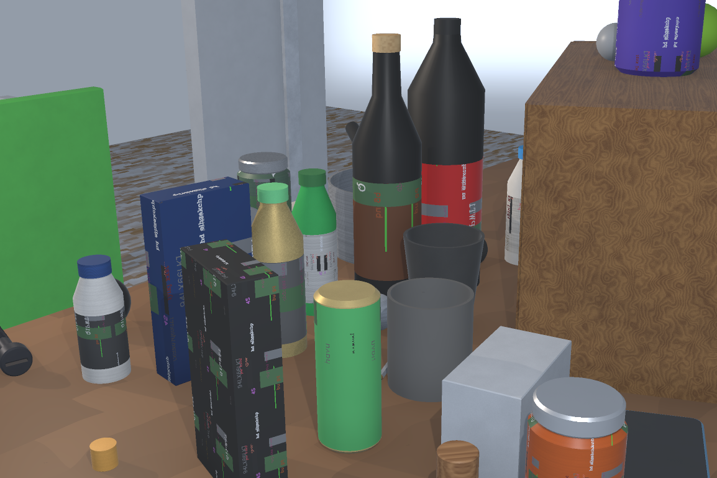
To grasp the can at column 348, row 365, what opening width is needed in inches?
~2 in
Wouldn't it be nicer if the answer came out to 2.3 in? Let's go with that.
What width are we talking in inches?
~2 in
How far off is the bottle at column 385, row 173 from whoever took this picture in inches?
~37.7 in
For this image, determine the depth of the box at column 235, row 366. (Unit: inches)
~24.5 in
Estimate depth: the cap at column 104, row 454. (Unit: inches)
~28 in
